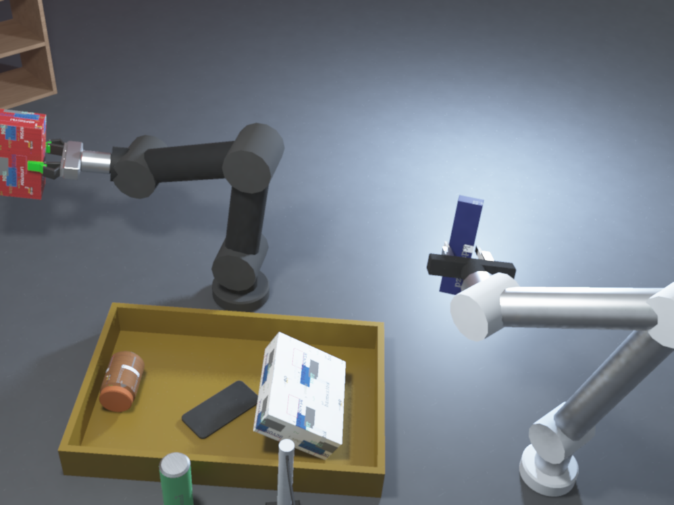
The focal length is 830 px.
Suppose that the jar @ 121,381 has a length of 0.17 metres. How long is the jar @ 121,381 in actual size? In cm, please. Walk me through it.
Real size ≈ 17.0 cm, as given
So the length is 17.0 cm.
